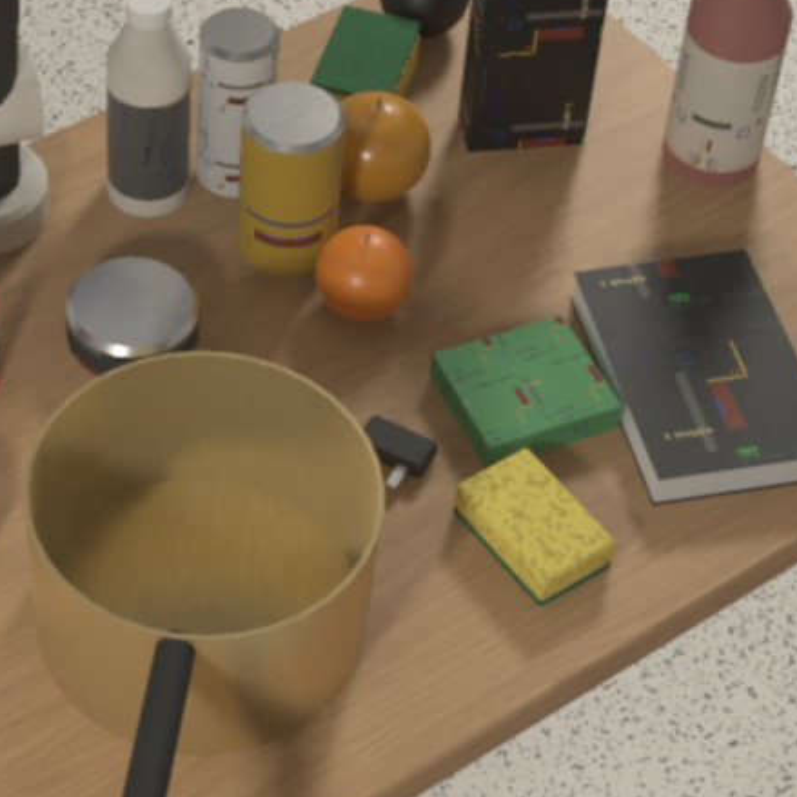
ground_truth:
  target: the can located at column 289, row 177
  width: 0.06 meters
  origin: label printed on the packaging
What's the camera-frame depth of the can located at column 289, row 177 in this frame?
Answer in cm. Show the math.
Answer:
True span ≈ 6.0 cm (your figure)
Edge pixels: (240, 176), (340, 182)
Span in the image = √((340 − 240)² + (182 − 176)²) = 100 px
Focal length ≈ 2540 px
Distance = focal length × true span ÷ span in the image = 2540 × 6.0 ÷ 100 = 152.4 cm
